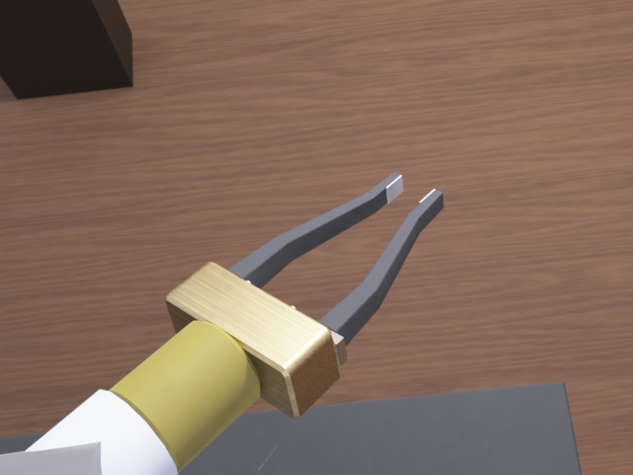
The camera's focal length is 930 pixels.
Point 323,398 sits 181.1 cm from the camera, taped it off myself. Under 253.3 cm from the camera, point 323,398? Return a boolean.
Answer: true
